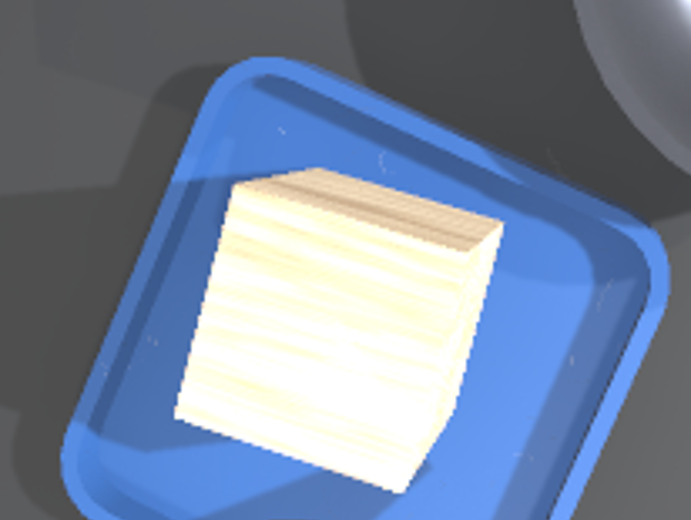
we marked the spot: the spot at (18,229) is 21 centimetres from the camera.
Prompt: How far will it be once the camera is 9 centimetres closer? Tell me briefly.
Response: That would be 12 centimetres.

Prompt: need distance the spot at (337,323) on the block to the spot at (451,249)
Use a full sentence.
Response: The vector from the spot at (337,323) on the block to the spot at (451,249) has a length of 2.1 centimetres.

